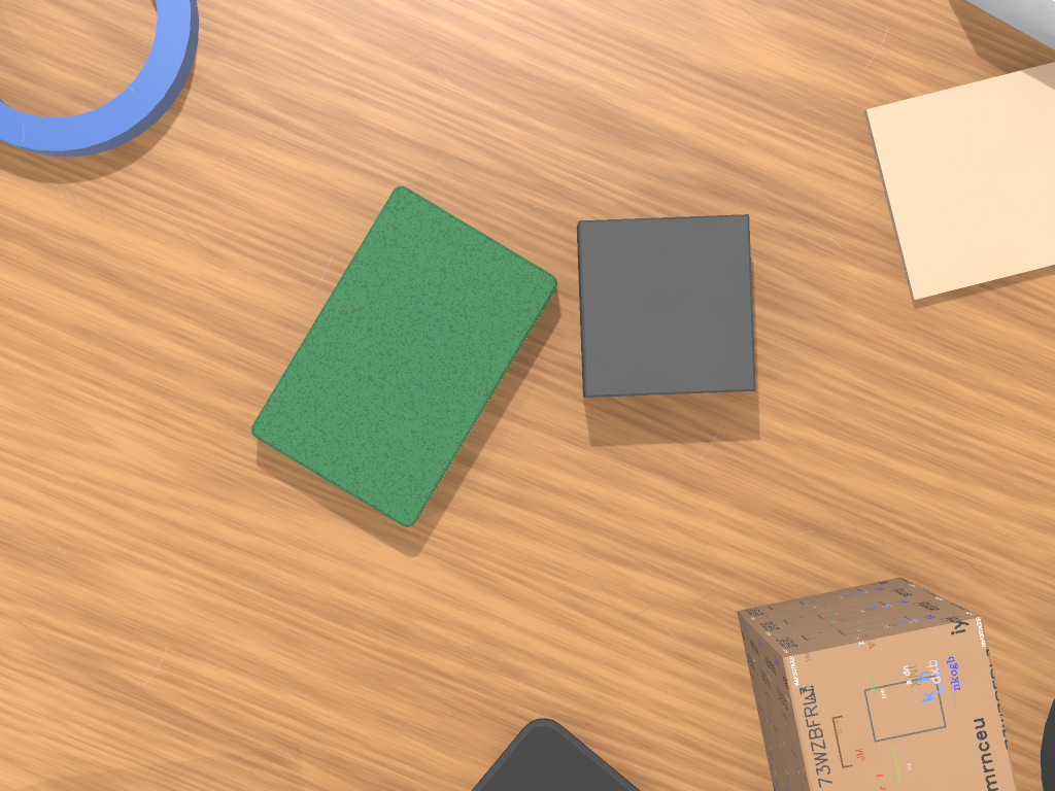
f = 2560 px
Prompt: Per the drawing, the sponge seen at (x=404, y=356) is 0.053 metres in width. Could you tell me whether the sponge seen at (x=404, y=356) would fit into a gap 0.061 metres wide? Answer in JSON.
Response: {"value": true}

